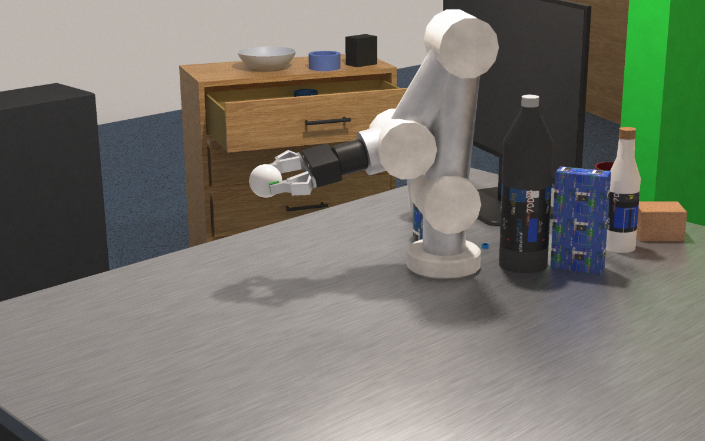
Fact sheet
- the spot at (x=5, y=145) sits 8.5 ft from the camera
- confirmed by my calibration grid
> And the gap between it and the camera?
8.5 ft
